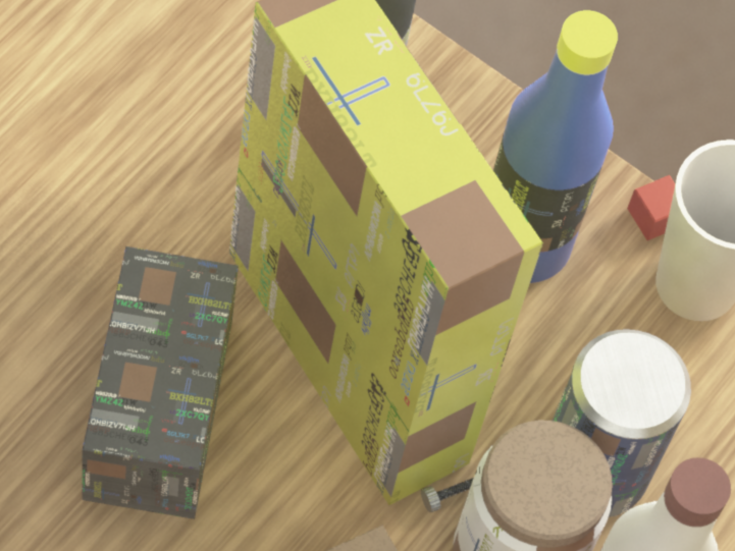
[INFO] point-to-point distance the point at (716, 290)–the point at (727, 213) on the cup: 0.06m
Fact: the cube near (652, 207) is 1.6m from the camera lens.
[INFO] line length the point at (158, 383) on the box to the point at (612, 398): 0.26m
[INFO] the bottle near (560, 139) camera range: 1.46m
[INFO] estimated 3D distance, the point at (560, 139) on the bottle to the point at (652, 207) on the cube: 0.16m
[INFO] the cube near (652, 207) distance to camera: 1.6m
